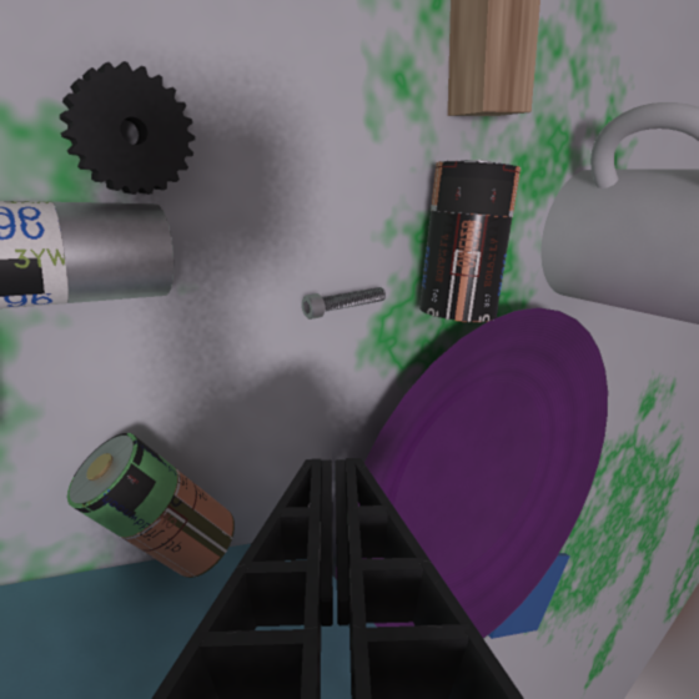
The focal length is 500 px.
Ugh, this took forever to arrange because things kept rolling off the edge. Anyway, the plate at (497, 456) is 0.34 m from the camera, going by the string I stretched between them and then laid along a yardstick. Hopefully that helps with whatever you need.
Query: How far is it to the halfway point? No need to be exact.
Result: 0.17 m.
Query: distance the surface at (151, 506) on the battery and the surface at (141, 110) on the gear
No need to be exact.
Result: Approx. 0.13 m.
